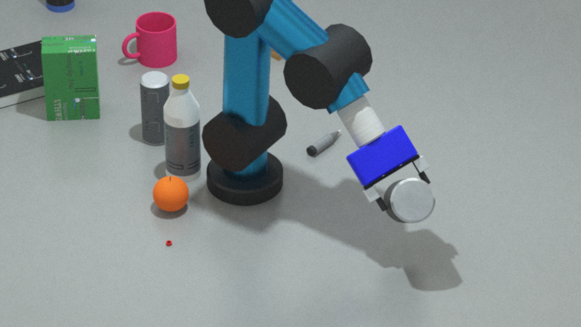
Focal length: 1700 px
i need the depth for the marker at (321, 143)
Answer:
Somewhere near 3.1 metres.
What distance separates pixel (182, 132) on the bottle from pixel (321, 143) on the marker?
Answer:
~0.3 metres
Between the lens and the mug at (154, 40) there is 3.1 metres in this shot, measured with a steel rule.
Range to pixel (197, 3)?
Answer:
The depth is 3.3 metres.
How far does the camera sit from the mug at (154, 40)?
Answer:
3.1 metres from the camera.
